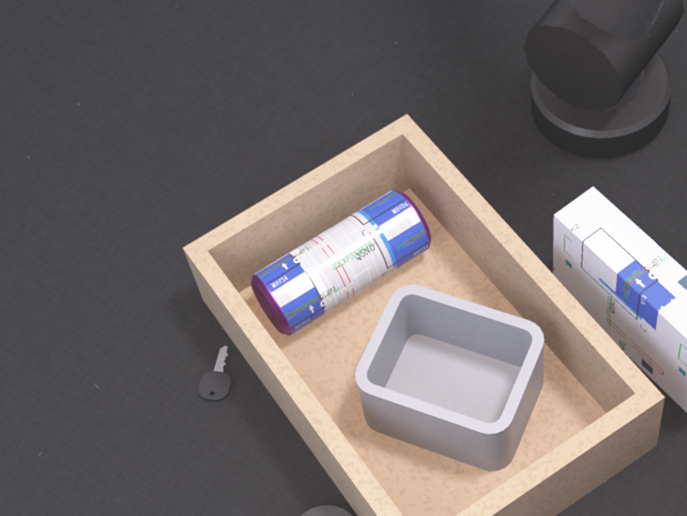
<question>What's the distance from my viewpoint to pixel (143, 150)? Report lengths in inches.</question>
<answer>46.6 inches</answer>
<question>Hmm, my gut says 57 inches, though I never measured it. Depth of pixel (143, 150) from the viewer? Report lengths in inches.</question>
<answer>46.6 inches</answer>
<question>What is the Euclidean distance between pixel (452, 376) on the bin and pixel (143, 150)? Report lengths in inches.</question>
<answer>13.4 inches</answer>
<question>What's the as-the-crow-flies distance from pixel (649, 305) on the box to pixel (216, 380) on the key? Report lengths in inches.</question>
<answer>12.8 inches</answer>
